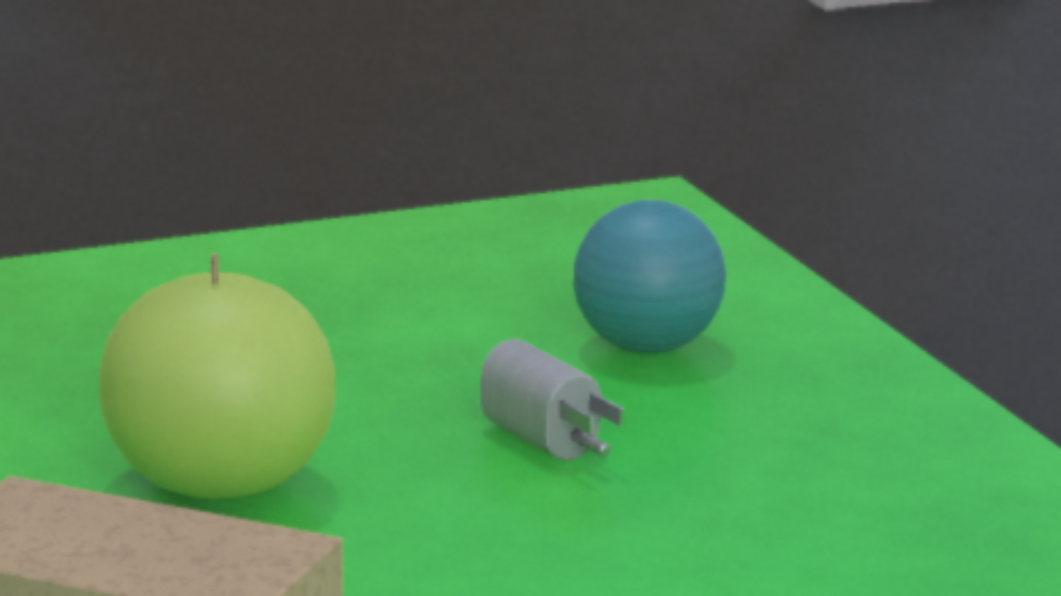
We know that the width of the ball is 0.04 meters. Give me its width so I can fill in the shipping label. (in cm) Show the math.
Real size ≈ 4.0 cm (as stated)
Answer: 4.0 cm
